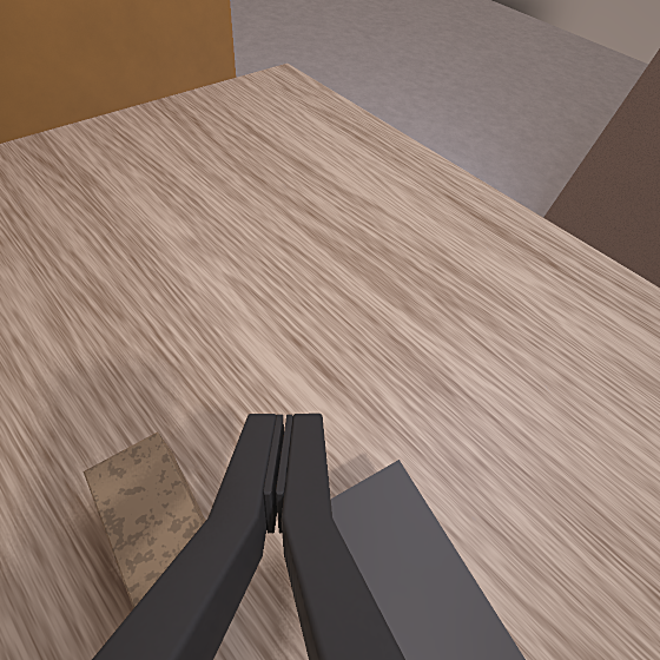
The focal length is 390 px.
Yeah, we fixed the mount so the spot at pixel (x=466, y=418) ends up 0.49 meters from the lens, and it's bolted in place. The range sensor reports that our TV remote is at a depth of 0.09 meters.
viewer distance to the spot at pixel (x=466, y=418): 0.49 meters
